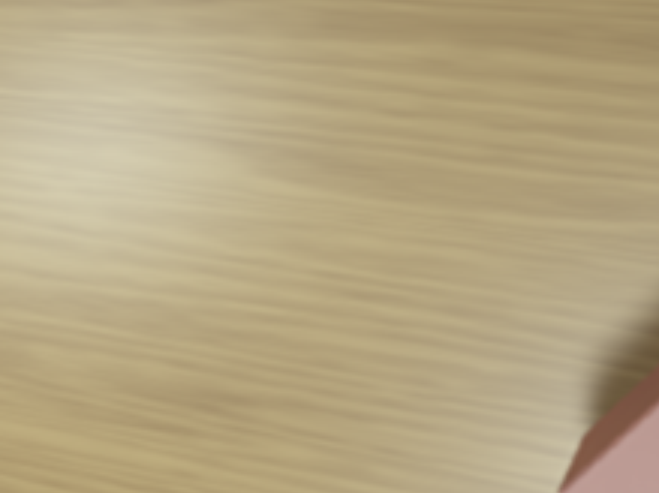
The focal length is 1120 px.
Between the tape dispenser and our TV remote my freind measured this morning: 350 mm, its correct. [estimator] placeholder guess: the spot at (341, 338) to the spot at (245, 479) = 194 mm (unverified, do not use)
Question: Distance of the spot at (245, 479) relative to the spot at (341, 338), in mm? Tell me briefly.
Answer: Around 47 mm, point to point.

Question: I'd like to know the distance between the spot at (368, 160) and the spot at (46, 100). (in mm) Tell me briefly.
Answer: Close to 79 mm.

